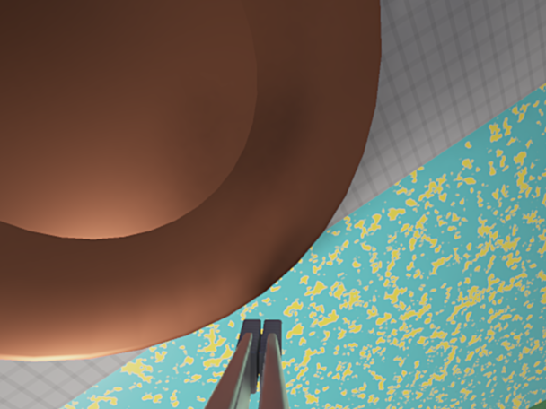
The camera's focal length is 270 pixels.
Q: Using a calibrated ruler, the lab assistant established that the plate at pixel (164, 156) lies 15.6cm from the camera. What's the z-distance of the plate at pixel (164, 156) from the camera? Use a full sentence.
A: The plate at pixel (164, 156) is at a depth of 15.6cm.
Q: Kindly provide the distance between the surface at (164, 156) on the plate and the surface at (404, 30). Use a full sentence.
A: Measured point to point, the surface at (164, 156) on the plate and the surface at (404, 30) are 16.7cm apart.
